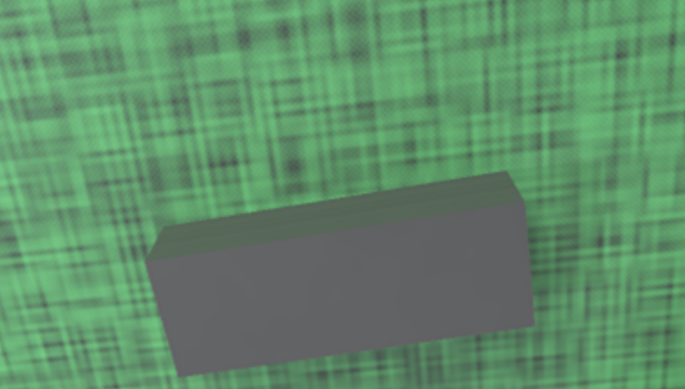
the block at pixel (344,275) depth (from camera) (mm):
199
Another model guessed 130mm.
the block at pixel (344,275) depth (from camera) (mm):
199
